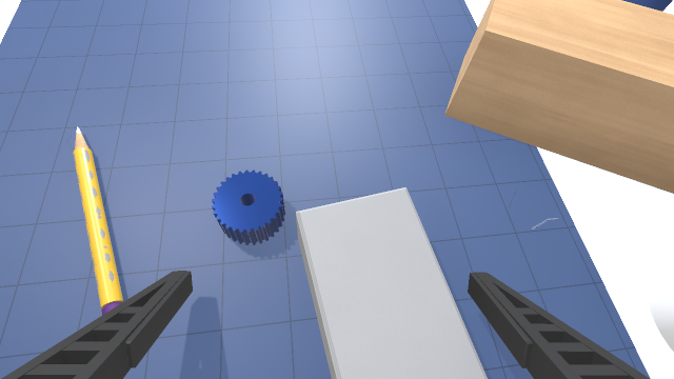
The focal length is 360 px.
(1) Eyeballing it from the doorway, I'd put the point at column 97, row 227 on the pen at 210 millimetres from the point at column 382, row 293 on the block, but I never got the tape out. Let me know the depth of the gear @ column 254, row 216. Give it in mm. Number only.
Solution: 148
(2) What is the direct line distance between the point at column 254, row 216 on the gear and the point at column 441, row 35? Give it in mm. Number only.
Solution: 178
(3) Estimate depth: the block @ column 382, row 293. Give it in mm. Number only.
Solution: 119
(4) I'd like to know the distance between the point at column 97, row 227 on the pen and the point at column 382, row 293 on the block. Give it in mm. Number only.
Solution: 122
